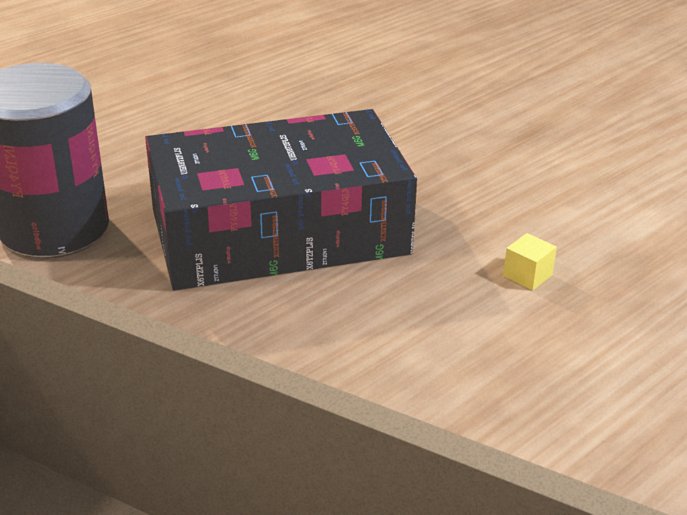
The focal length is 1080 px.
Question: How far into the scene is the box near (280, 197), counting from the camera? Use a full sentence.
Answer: The camera is separated from the box near (280, 197) by 0.67 m.

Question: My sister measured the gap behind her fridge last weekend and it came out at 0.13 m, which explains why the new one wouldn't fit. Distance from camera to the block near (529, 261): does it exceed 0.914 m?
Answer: No.

